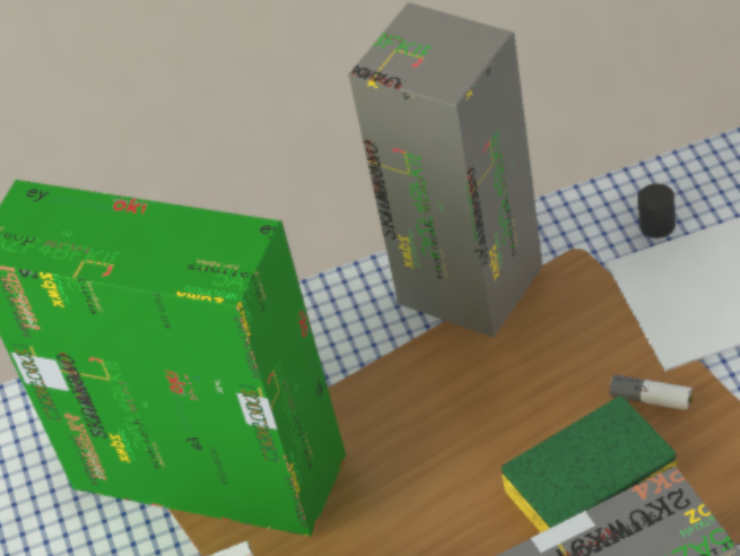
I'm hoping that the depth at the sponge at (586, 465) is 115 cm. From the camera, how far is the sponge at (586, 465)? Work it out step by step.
Physical size ~ 9.5 cm
Edge pixels: (520, 506), (653, 428)
Apparent size = sqrt((653 - 520)**2 + (506 - 428)**2) = 154 px
Focal length ~ 1900 px
Distance = focal length * physical size / apparent size = 1900 * 9.5 / 154 = 117.2 cm
